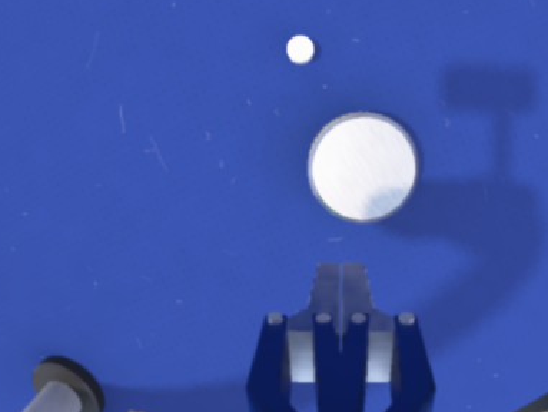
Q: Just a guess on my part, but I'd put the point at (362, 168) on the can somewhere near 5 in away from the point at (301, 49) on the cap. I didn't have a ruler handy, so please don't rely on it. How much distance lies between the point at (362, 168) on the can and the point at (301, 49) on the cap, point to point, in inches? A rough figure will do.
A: Around 4 in.
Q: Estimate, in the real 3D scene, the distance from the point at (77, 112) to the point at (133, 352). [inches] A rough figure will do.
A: Roughly 9 in in a straight line.
